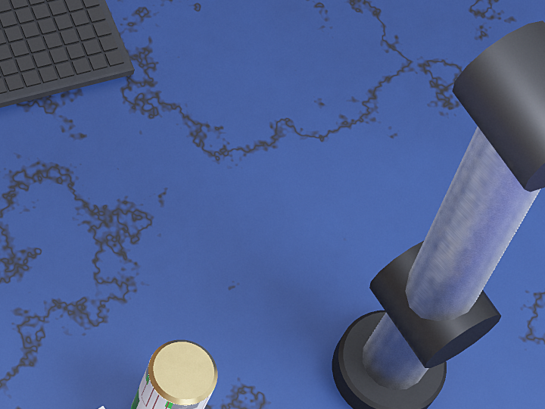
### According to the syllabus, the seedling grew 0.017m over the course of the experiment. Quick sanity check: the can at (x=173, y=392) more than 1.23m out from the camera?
yep

